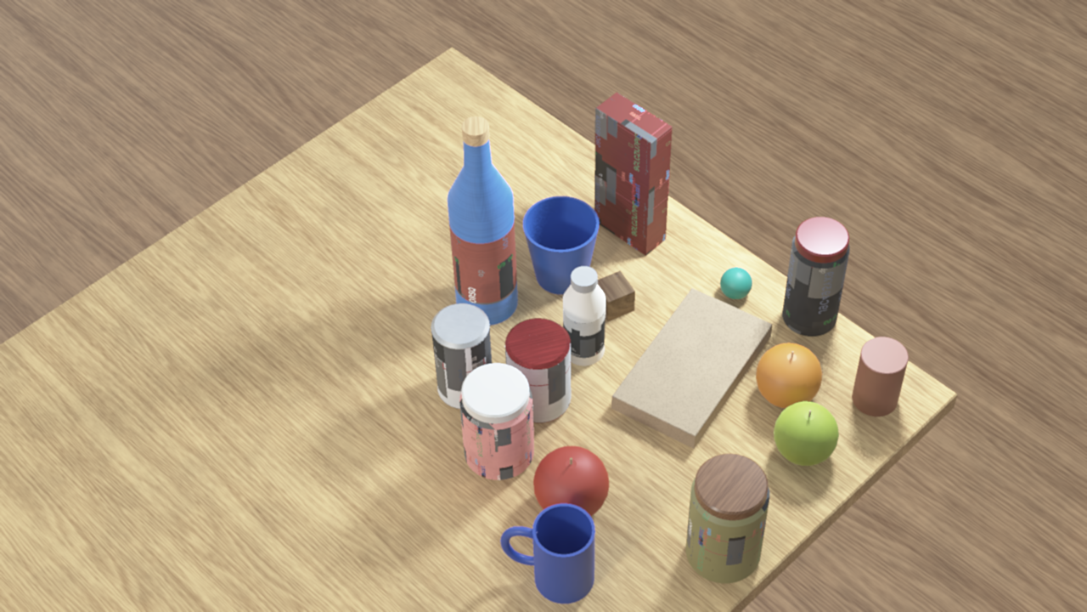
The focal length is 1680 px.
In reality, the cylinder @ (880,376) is 5cm wide.
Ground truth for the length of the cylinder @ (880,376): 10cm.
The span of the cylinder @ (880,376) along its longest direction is 10cm.
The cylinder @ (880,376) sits 198cm from the camera.
